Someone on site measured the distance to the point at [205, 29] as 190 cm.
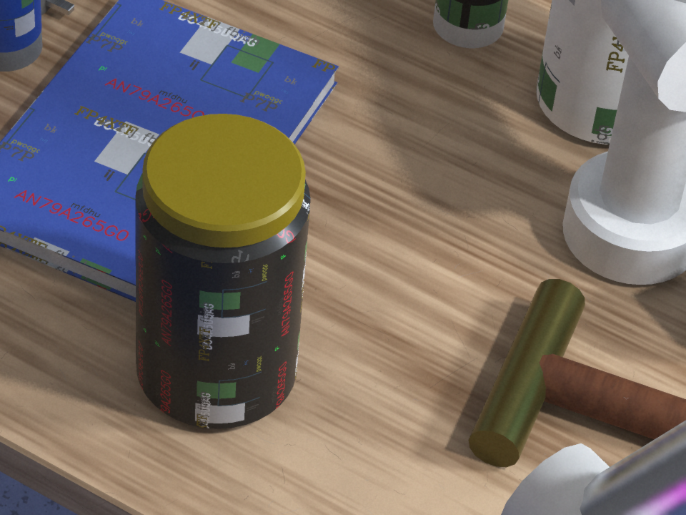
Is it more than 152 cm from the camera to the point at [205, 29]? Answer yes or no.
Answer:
Yes.
